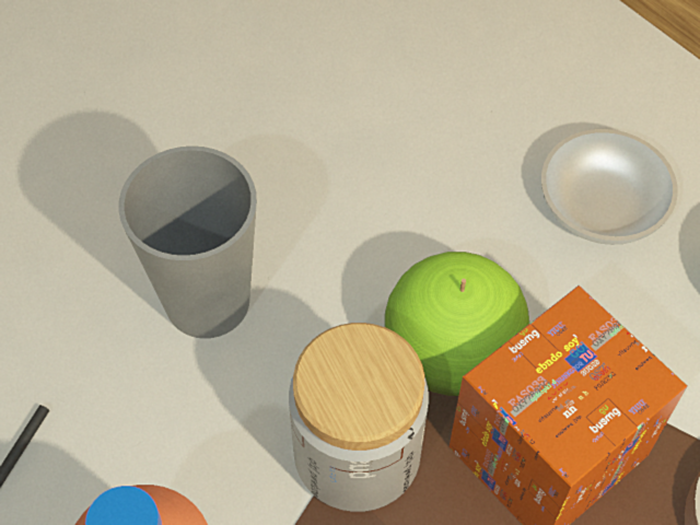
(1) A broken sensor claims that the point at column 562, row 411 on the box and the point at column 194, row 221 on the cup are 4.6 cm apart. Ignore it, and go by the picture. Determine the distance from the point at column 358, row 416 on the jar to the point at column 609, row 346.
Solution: About 13.4 cm apart.
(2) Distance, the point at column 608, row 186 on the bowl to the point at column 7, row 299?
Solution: 38.3 cm or so.
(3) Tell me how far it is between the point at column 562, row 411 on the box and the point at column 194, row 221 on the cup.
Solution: It comes to 24.6 cm.
